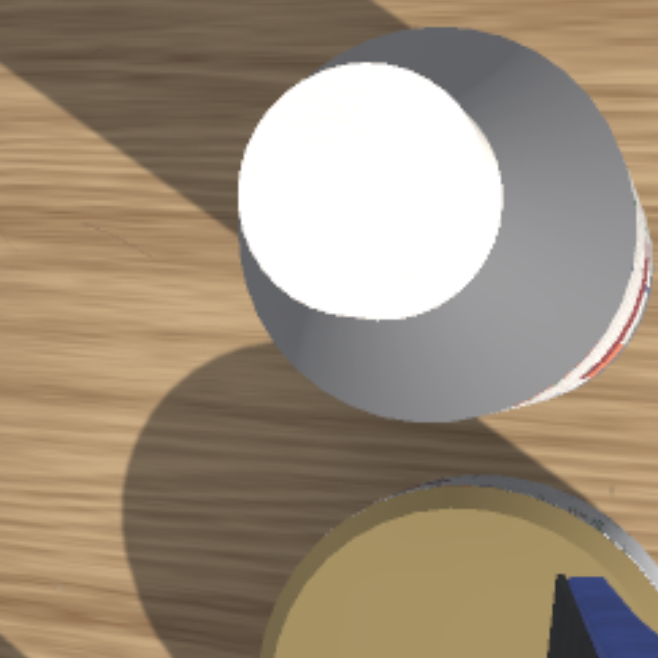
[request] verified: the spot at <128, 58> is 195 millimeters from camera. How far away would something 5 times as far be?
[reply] It works out to 975 millimeters.
